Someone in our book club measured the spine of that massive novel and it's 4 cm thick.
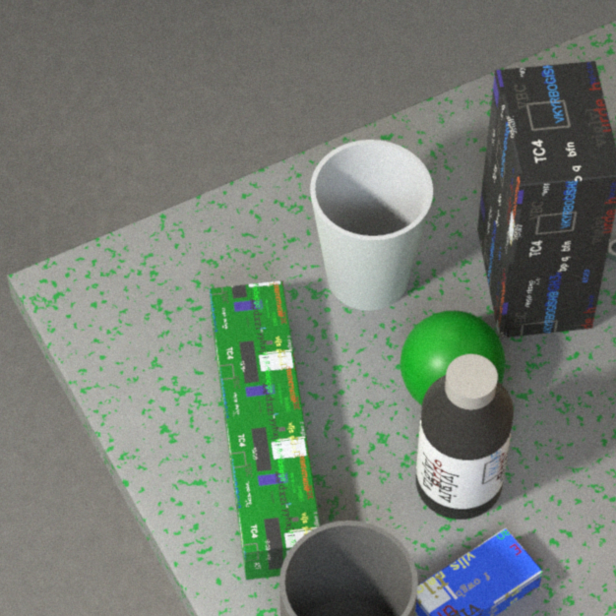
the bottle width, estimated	5 cm
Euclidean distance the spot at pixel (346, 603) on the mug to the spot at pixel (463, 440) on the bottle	13 cm
